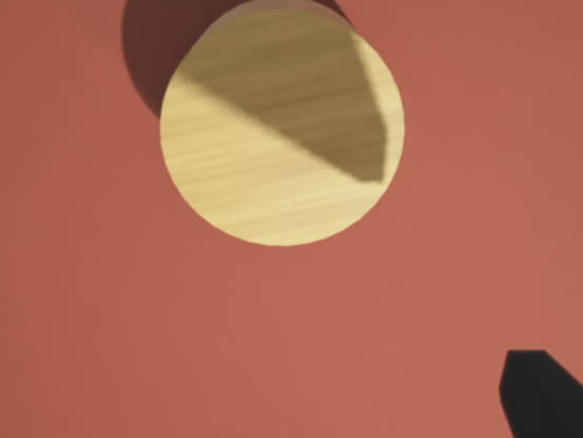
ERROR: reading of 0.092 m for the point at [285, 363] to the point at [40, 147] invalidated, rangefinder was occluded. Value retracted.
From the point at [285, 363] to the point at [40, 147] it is 0.086 m.
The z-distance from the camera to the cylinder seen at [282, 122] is 0.106 m.
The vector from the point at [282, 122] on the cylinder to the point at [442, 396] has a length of 0.105 m.
